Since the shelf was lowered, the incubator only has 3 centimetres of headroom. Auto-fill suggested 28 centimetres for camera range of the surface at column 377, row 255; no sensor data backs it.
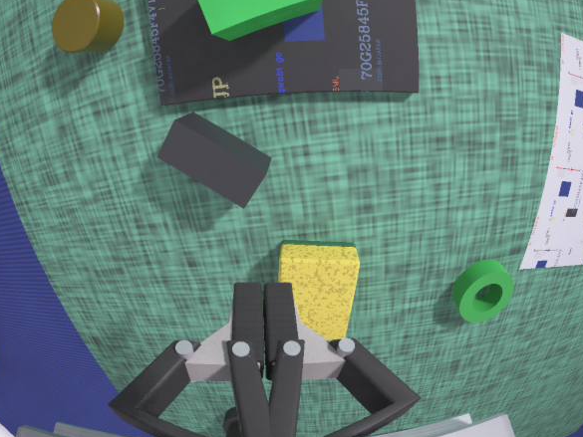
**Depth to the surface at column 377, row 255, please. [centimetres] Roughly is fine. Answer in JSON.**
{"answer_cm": 25}

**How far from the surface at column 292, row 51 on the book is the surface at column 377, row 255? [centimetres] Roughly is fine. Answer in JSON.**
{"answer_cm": 16}

